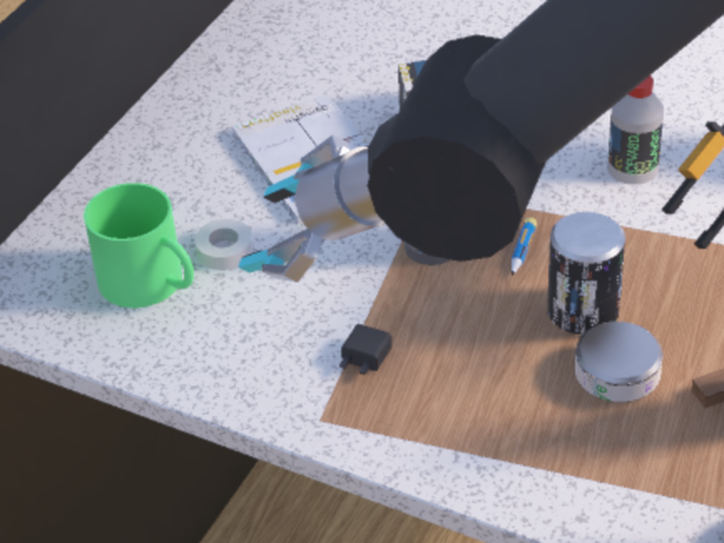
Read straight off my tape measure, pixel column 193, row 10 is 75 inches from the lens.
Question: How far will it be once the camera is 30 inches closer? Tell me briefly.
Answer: That comes to 45 inches.

